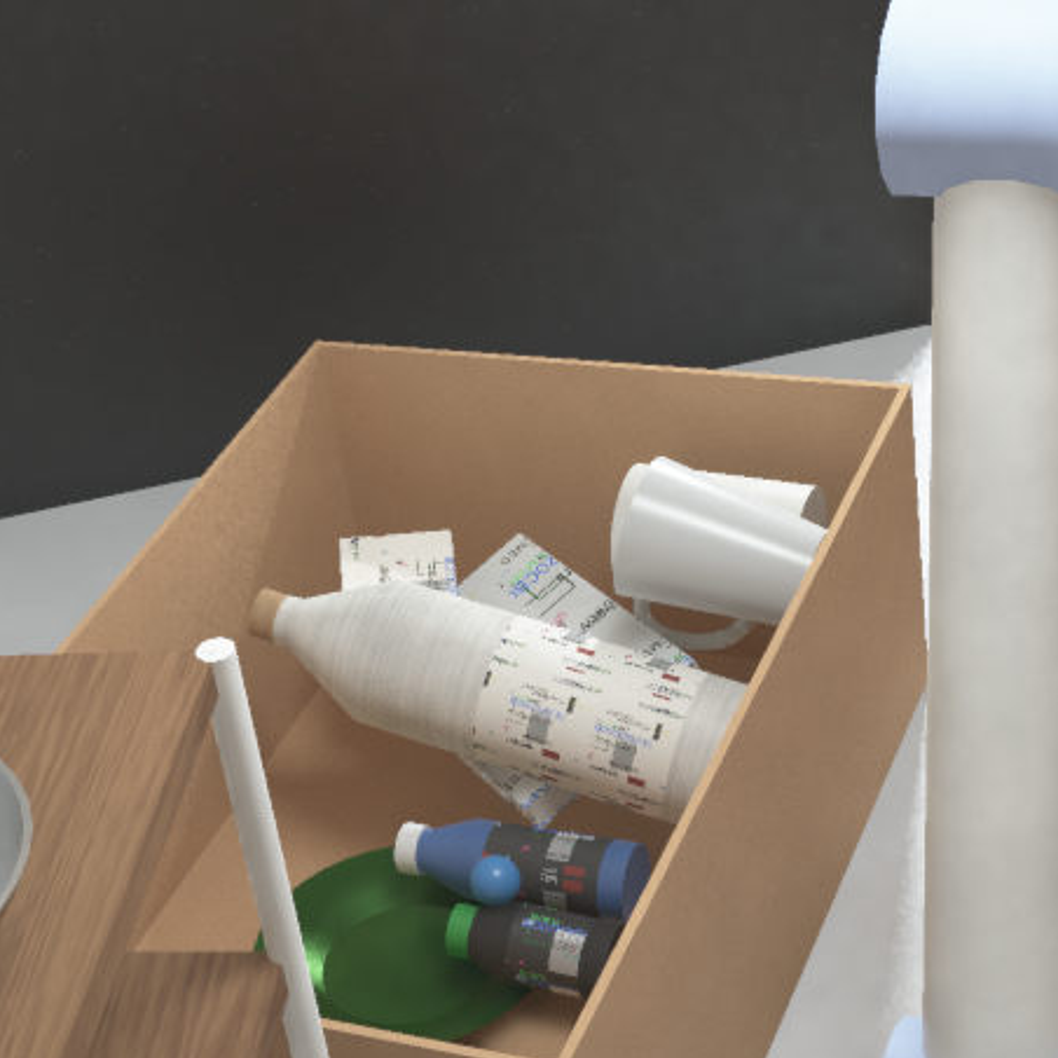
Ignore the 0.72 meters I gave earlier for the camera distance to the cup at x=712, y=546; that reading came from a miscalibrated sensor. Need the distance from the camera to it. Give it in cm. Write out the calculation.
Real span ≈ 10.1 cm
Opposite edges: (629, 520), (793, 593)
Apparent span = √((793 − 629)² + (593 − 520)²) = 180 px
Focal length ≈ 2690 px
Depth = focal length × real span ÷ apparent span = 2690 × 10.1 ÷ 180 = 150.9 cm
